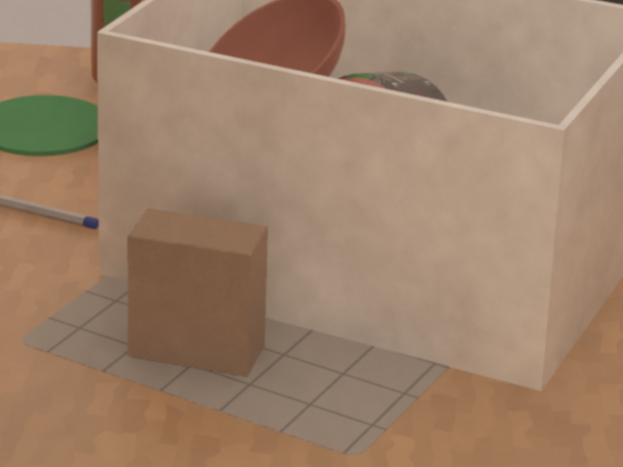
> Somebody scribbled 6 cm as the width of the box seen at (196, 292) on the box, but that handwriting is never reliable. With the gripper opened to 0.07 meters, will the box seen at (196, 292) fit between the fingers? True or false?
False.
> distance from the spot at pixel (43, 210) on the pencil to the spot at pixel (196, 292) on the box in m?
Approx. 0.23 meters.
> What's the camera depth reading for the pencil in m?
Approx. 1.5 meters.
